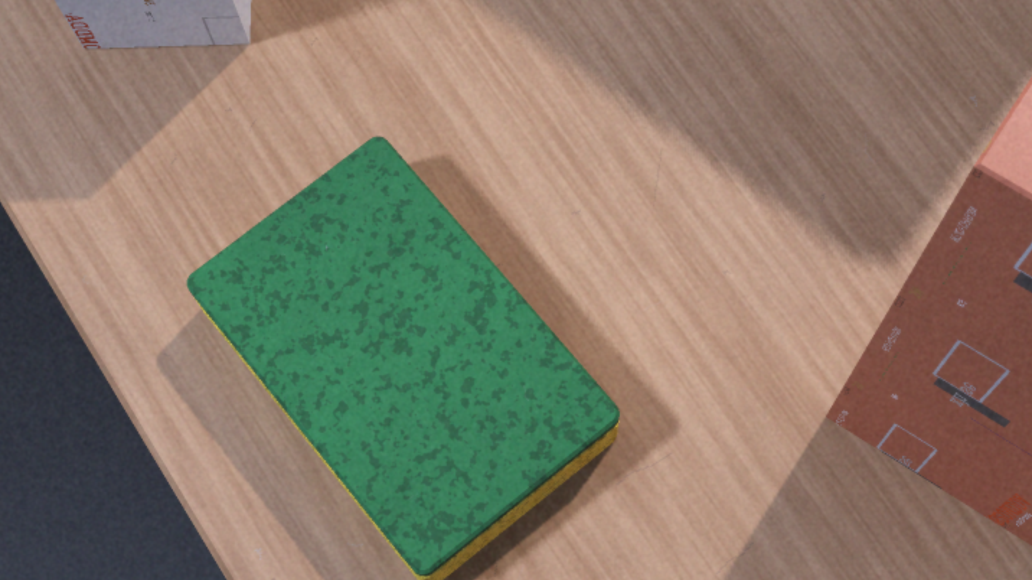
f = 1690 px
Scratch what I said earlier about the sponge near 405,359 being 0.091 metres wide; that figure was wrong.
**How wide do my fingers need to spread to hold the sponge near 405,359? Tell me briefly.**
0.073 metres wide.

